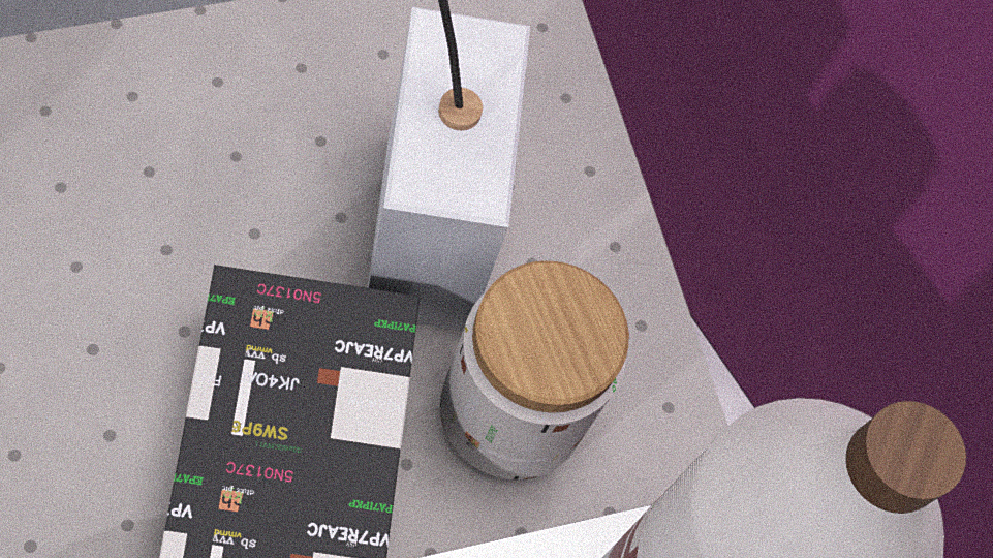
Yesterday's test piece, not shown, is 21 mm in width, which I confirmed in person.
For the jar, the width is 71 mm.
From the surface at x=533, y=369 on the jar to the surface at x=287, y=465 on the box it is 121 mm.
